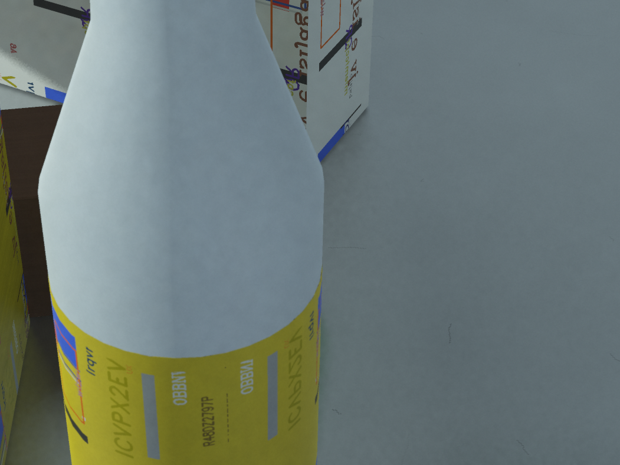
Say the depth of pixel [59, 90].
The camera is 57.1 cm from pixel [59, 90].

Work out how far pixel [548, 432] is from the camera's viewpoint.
44.5 cm or so.

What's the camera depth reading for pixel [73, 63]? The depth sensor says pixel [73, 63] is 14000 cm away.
About 55.9 cm, going by the photo. Is 14000 cm a typo?

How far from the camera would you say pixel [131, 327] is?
I'd estimate 29.9 cm.

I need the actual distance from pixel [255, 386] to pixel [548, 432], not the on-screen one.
The distance is about 15.8 cm.

